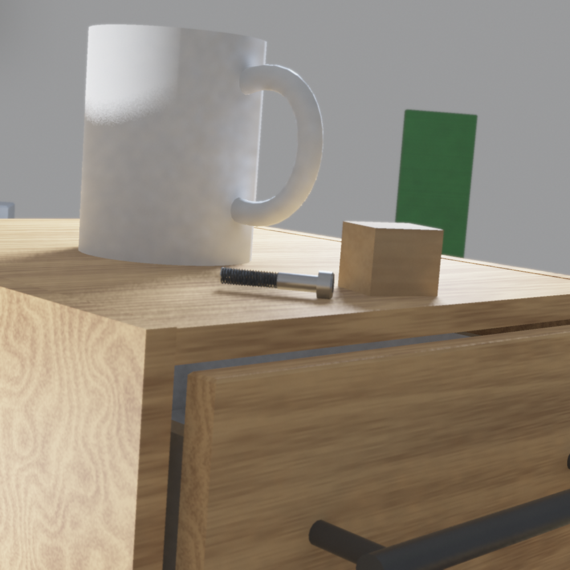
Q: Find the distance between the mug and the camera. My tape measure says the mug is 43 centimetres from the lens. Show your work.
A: Distance from the camera: about 43.0 cm (given)
So the depth is 43.0 cm.
